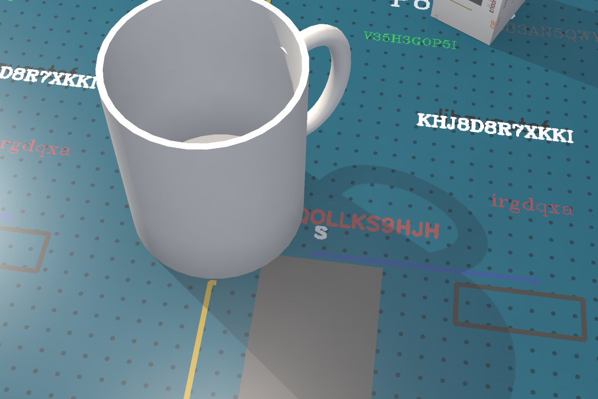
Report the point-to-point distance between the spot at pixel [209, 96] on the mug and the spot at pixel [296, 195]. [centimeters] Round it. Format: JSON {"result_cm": 8}
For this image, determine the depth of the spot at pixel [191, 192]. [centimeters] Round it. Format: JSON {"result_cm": 38}
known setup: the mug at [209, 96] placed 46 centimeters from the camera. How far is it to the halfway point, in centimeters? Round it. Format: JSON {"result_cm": 23}
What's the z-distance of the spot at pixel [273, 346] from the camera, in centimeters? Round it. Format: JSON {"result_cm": 43}
